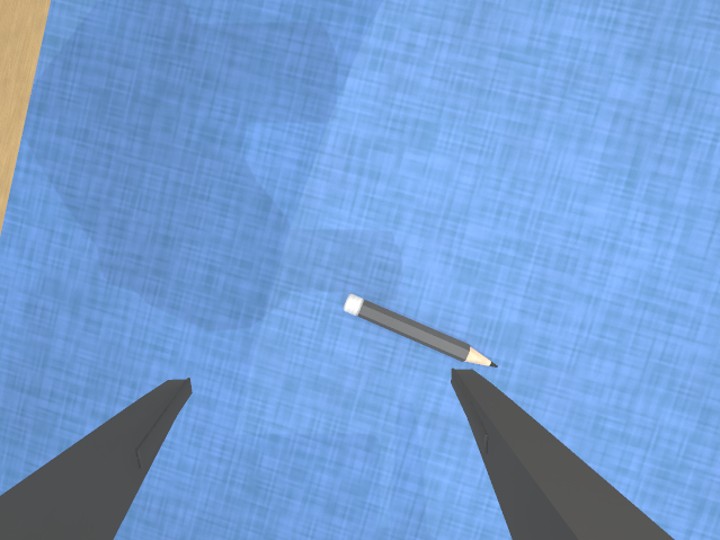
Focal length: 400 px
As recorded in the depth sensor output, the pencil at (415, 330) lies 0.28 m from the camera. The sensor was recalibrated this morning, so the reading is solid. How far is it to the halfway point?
0.14 m
